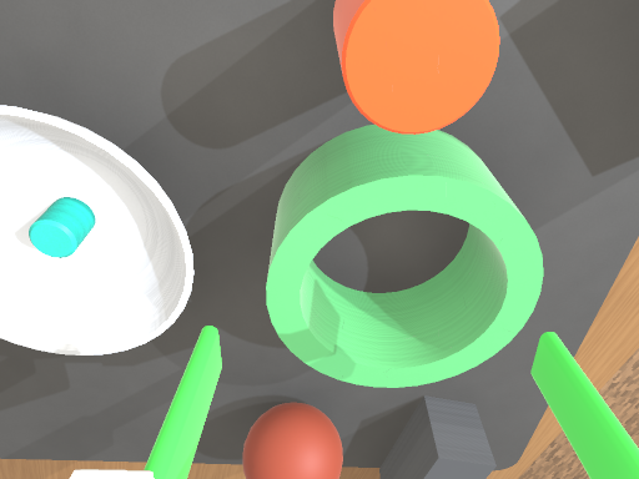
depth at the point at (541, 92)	0.174 meters
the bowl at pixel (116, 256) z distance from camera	0.21 meters
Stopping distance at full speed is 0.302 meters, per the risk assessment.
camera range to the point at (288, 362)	0.257 meters
